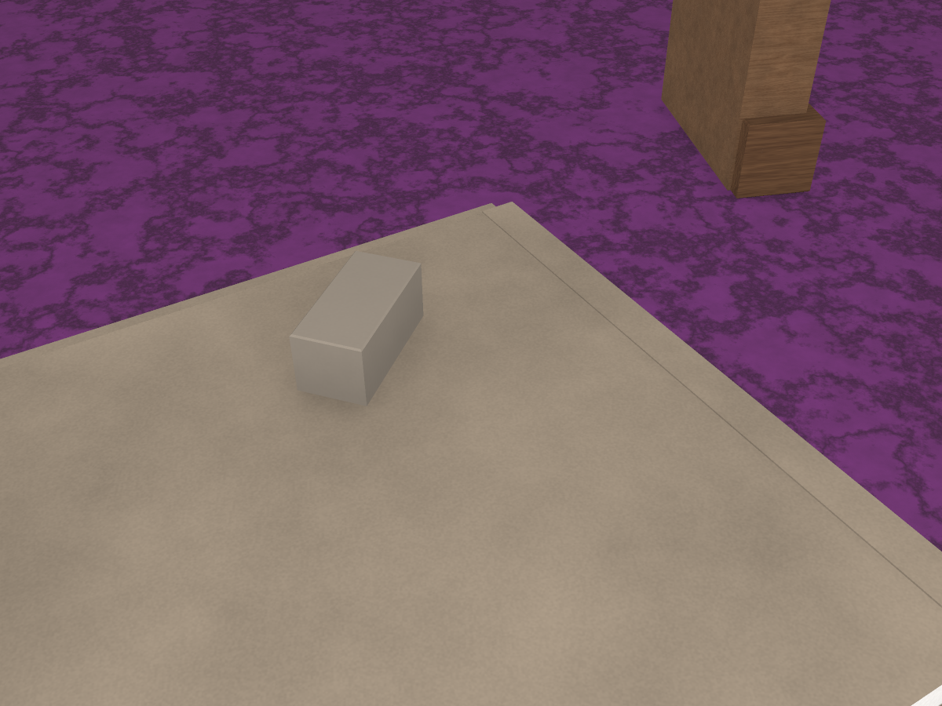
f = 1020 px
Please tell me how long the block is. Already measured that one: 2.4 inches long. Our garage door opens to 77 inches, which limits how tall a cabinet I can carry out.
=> 2.4 inches.
